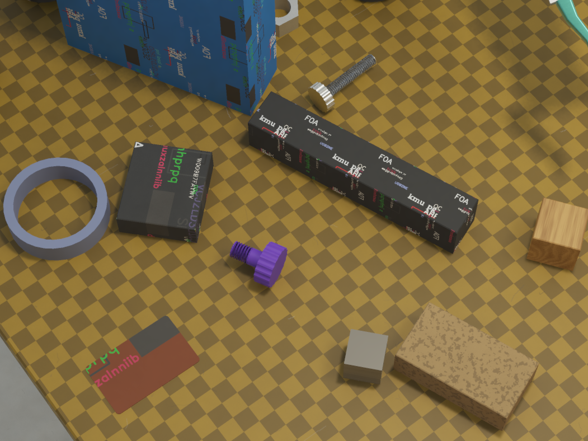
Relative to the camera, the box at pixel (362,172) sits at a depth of 1.29 meters.
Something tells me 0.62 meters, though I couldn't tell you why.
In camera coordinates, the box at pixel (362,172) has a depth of 1.29 meters.
